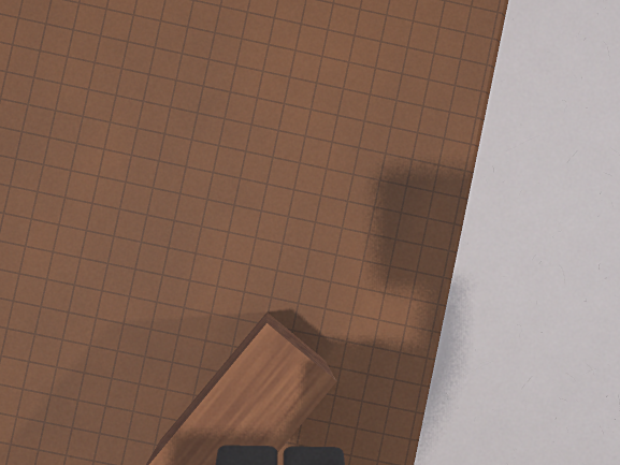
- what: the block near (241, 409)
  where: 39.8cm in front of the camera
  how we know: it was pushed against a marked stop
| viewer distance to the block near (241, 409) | 39.8cm |
